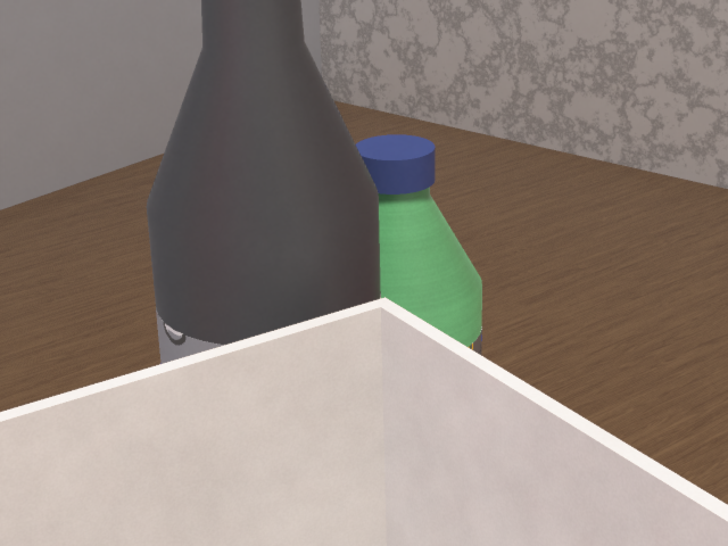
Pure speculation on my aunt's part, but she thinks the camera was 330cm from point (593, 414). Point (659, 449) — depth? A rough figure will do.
Around 232cm.

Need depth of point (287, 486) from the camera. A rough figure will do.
Around 42cm.

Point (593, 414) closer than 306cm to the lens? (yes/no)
Yes.

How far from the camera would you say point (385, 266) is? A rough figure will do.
Around 51cm.

